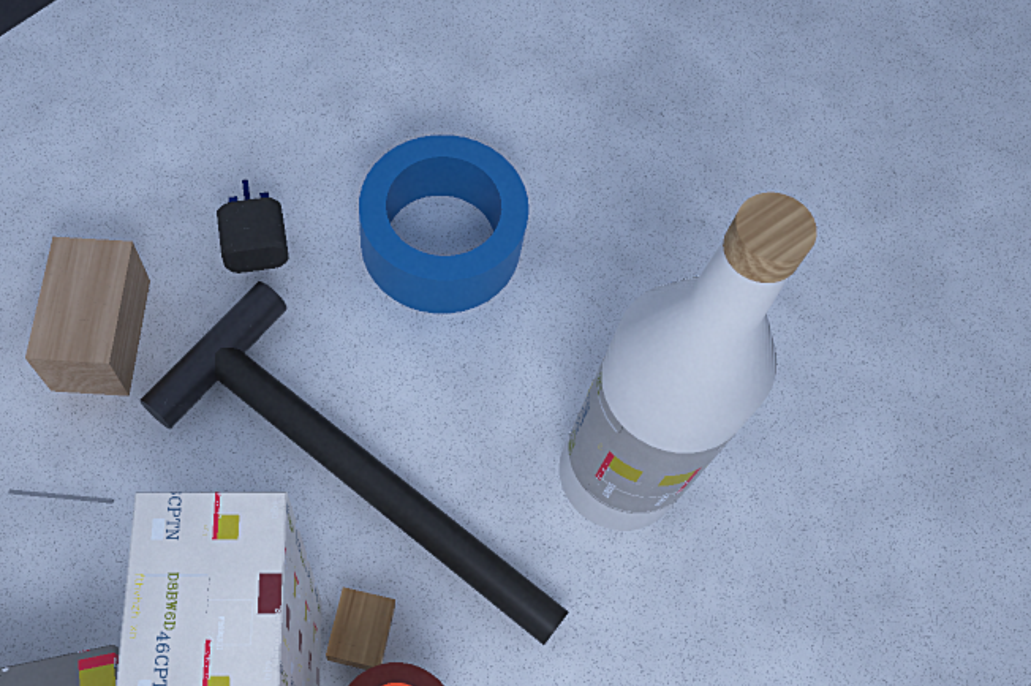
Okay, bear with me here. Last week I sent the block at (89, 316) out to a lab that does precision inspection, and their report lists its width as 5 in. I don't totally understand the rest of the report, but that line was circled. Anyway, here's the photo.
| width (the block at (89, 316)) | 5 in |
